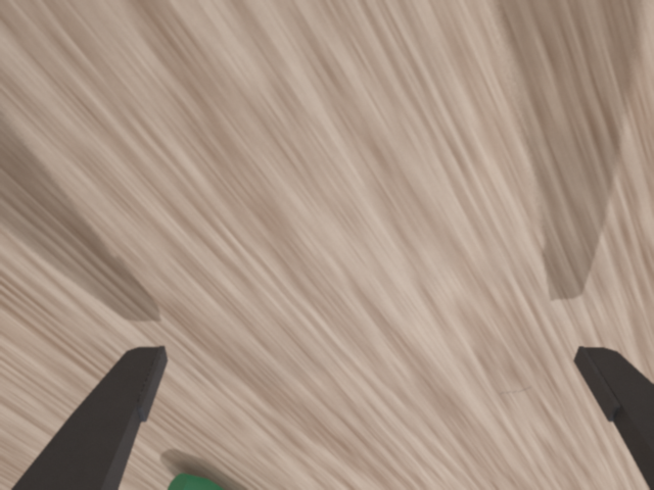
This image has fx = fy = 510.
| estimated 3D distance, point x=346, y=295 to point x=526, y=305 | 37 millimetres |
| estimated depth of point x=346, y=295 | 101 millimetres |
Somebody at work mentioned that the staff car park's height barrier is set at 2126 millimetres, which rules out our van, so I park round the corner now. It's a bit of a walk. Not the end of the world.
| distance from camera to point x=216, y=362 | 109 millimetres |
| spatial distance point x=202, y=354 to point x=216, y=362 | 4 millimetres |
